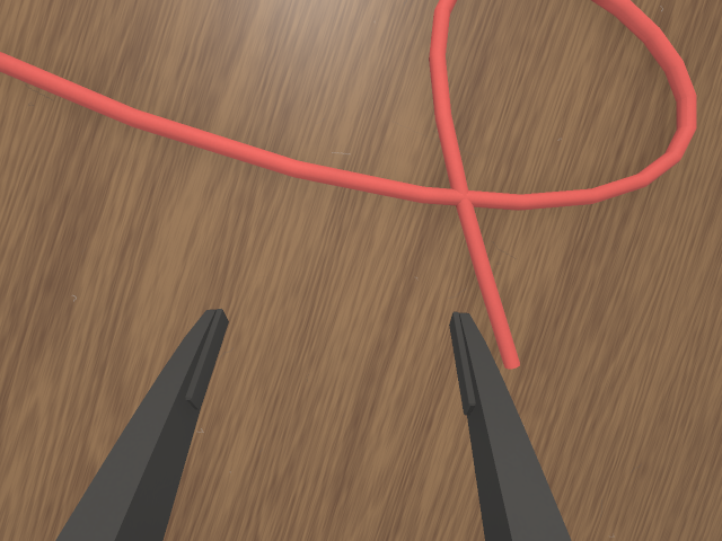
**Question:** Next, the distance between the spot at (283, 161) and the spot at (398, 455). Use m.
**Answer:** 0.133 metres

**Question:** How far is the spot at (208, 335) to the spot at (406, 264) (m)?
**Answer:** 0.085 metres

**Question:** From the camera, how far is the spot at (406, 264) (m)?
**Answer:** 0.155 metres

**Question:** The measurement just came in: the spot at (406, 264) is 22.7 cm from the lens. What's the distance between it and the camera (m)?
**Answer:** 0.227 metres

